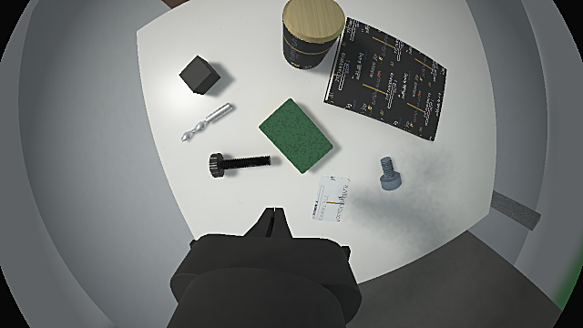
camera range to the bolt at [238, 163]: 28.3 cm
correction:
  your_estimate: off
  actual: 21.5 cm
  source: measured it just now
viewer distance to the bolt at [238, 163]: 21.5 cm
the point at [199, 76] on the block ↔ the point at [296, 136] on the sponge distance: 12.7 cm
